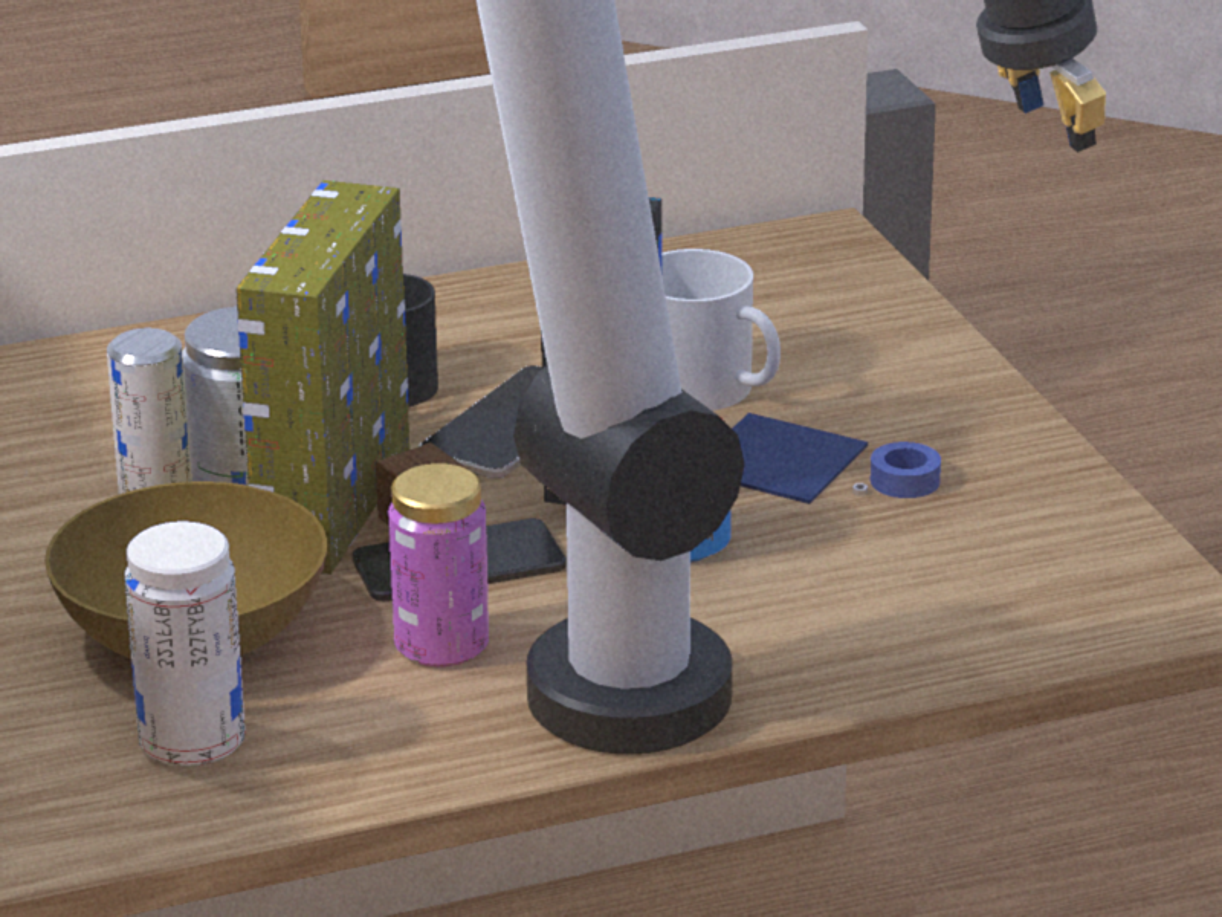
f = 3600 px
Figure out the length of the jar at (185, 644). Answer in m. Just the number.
0.16
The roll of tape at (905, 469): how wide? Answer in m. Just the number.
0.05
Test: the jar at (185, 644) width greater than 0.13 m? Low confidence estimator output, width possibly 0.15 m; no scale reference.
No
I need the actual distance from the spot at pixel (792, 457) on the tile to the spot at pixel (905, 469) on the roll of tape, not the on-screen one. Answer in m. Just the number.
0.09
